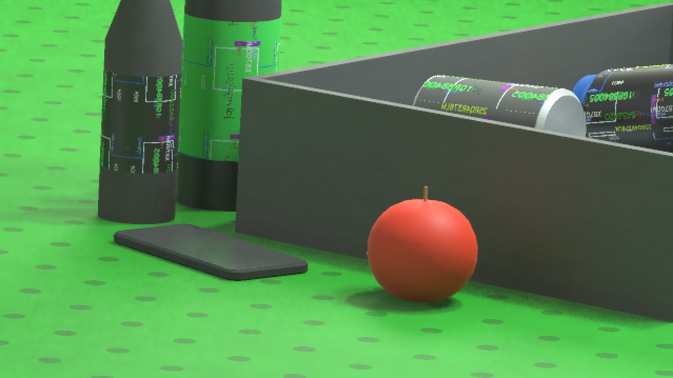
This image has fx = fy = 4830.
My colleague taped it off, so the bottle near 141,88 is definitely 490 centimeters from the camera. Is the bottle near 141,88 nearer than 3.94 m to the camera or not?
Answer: No
